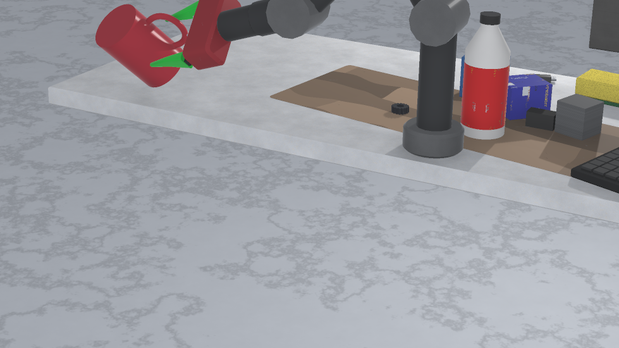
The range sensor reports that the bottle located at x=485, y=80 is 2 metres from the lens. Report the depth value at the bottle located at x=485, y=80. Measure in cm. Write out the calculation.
Depth = 200.0 cm (your figure)
So the depth is 200.0 cm.
